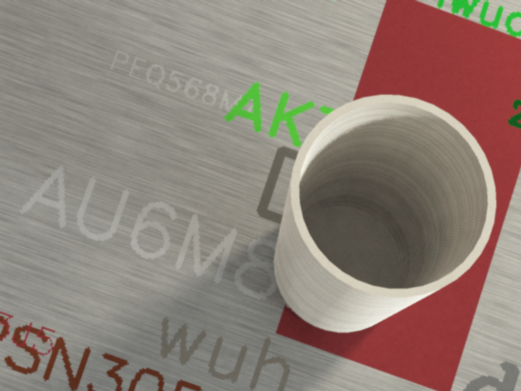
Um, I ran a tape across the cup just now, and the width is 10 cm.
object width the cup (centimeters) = 10
